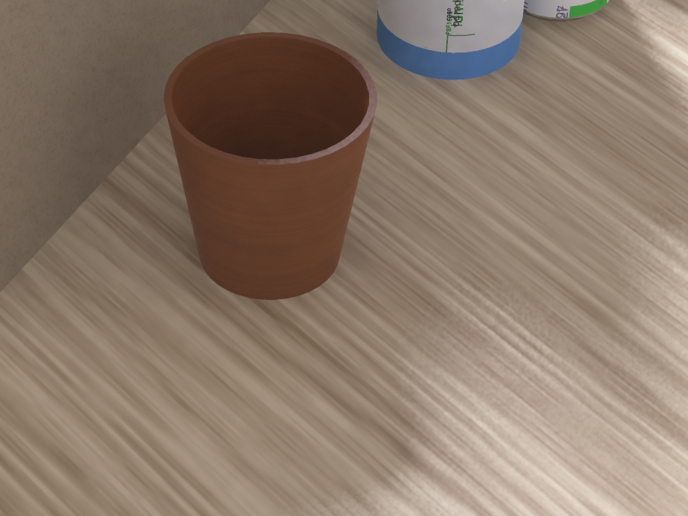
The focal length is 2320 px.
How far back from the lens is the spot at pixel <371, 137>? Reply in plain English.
Maybe 99 centimetres.
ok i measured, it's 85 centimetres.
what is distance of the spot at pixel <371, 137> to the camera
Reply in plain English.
The depth is 85 centimetres.
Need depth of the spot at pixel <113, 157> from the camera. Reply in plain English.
Depth: 82.9 centimetres.
